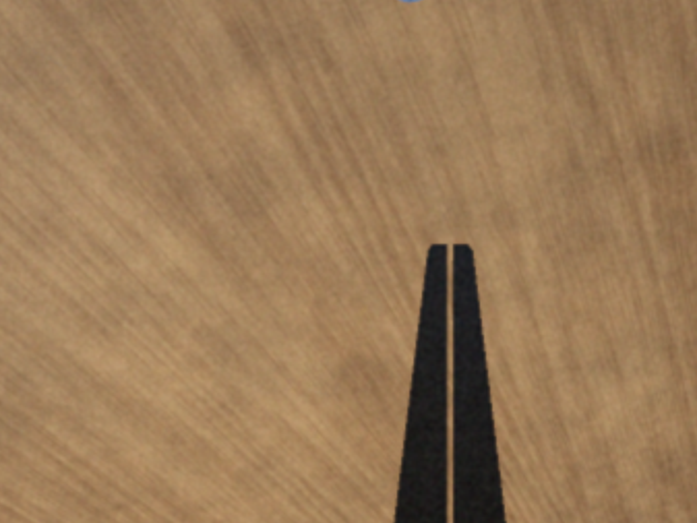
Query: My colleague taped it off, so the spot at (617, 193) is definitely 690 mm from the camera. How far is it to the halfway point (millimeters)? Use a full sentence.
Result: That would be 345 mm.
